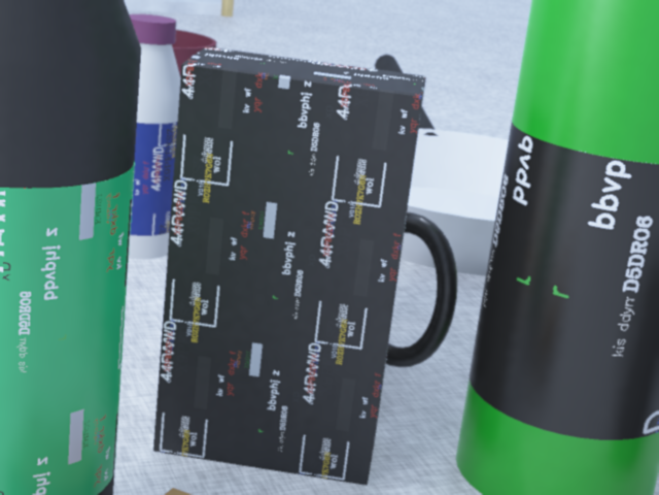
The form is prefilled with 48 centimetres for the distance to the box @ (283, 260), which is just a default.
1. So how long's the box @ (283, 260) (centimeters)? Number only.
17.2
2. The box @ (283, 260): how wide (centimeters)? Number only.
9.3
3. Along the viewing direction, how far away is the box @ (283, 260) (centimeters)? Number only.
47.5
